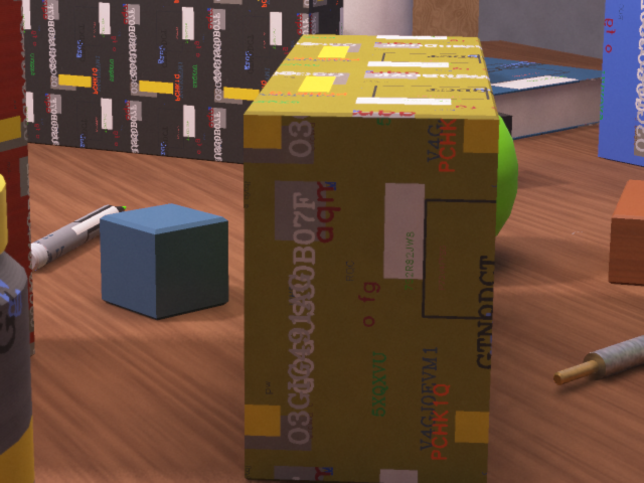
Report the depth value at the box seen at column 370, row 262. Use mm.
388
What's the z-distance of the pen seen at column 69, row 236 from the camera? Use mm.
628
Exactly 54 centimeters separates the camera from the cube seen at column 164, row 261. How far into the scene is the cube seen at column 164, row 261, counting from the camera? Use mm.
540
